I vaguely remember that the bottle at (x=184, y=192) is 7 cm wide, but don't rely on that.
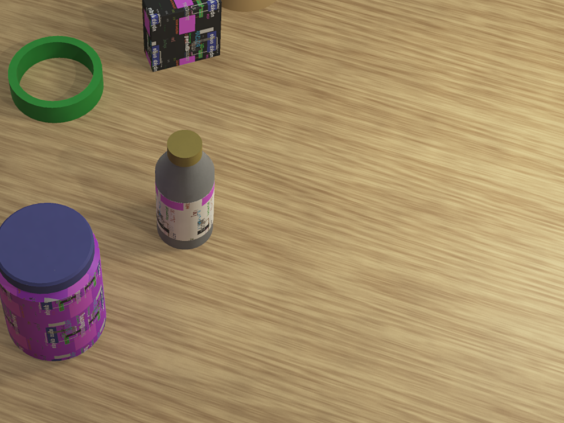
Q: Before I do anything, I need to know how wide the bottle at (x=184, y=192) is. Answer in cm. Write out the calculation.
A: Depth ≈ 110.1 cm
Endpoints: (155, 189), (214, 189)
Size in pixels = 214 - 155 = 59 px
Focal length ≈ 1270 px
Physical size = depth · size in pixels / focal length = 110.1 · 59 / 1270 = 5.1 cm
